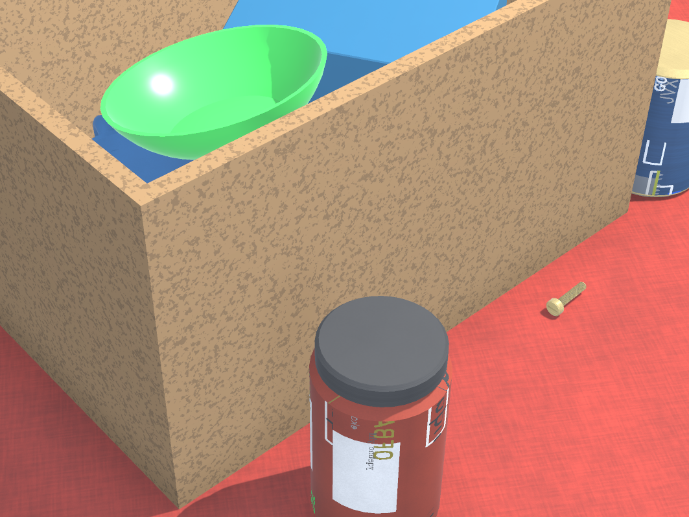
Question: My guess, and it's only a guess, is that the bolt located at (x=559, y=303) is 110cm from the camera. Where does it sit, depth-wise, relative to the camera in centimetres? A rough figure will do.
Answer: 82cm

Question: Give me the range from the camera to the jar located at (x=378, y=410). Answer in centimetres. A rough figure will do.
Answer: 61cm

